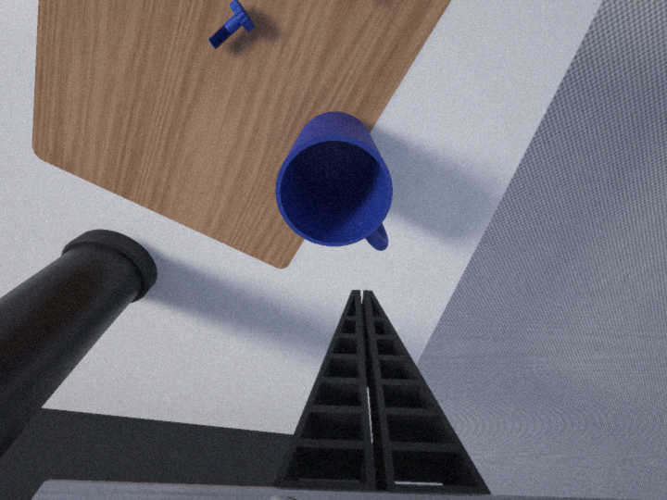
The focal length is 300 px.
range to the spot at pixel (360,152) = 26.6 cm
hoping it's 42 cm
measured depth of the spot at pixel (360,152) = 26.6 cm
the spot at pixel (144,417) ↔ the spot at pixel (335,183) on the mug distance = 52.5 cm
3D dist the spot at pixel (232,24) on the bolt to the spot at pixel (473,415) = 201.2 cm
